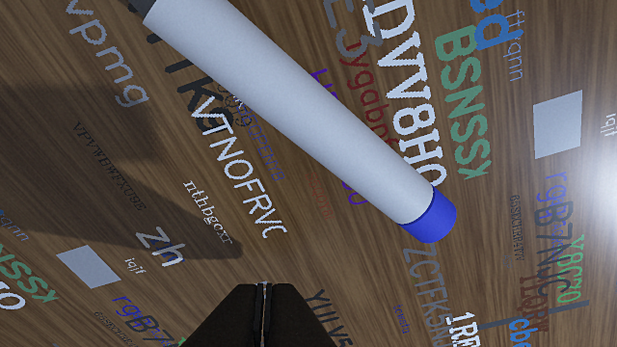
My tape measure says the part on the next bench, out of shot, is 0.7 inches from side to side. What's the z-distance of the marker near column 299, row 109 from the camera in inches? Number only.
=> 3.7
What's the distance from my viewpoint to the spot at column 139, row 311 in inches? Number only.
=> 6.3
